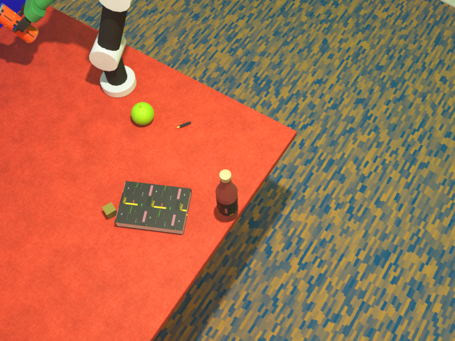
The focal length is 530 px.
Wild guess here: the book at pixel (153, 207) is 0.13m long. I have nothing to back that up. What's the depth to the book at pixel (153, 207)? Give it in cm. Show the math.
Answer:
True span ~ 20.2 cm
Opposite edges: (119, 203), (187, 211)
Span in the image = sqrt((187 - 119)**2 + (211 - 203)**2) = 68 px
Distance = focal length * true span / span in the image = 530 * 20.2 / 68 = 157.4 cm
